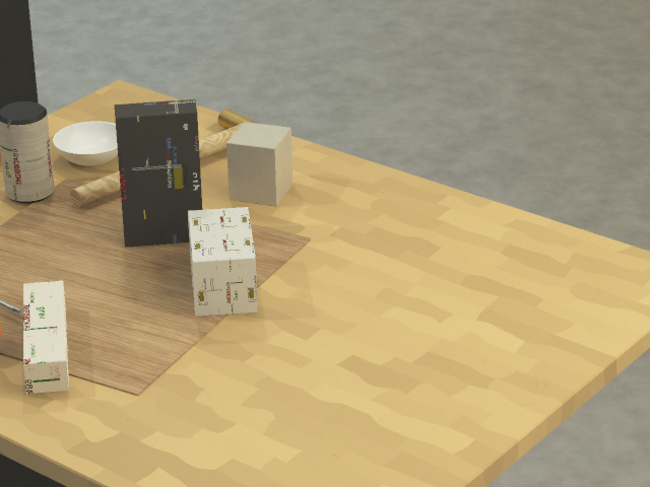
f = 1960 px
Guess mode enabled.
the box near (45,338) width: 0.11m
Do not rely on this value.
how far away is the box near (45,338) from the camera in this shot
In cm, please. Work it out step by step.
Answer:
Actual size ≈ 4.8 cm
Edge pixels: (23, 338), (66, 336)
Size in the image = √((66 - 23)² + (338 - 336)²) = 43 px
Distance = focal length · actual size / size in the image = 1960 · 4.8 / 43 = 218.8 cm
